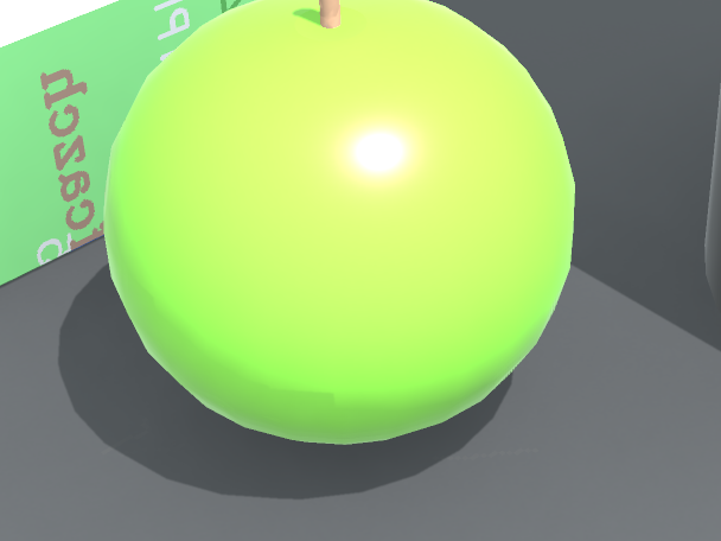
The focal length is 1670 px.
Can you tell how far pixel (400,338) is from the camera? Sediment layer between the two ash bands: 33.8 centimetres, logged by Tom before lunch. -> 19.4 centimetres
